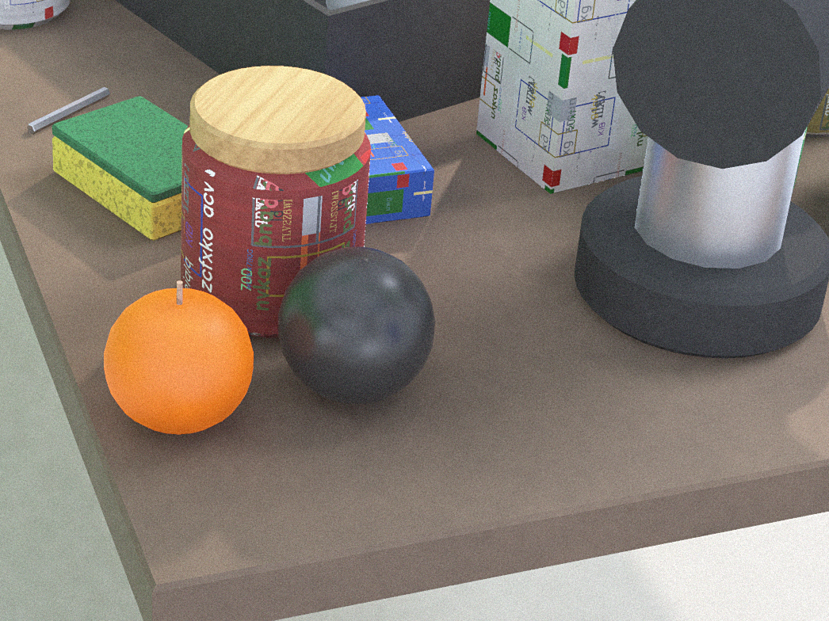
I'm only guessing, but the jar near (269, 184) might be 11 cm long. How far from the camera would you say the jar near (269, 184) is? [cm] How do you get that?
Real size ≈ 12.2 cm
Edge pixels: (270, 337), (279, 65)
Apparent size = √((279 - 270)² + (337 - 65)²) = 272 px
Focal length ≈ 1930 px
Distance = focal length × real size / apparent size = 1930 × 12.2 / 272 = 86.6 cm
